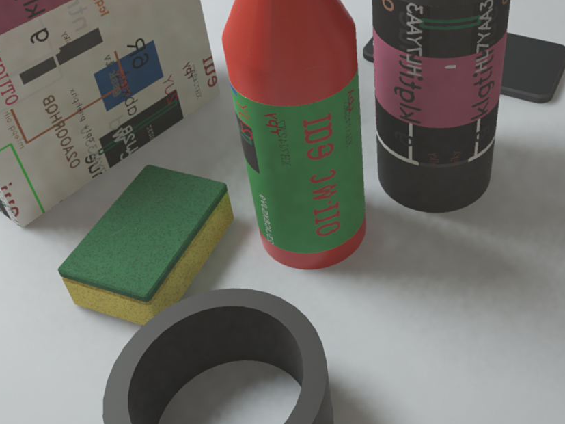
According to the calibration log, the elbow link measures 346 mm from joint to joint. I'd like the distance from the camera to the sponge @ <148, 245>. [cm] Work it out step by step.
Real size ≈ 9.4 cm
Edges: (96, 310), (208, 179)
Size in pixels = sqrt((208 - 96)^2 + (310 - 179)^2) = 172 px
Focal length ≈ 710 px
Depth = focal length * real size / size in pixels = 710 * 9.4 / 172 = 38.8 cm
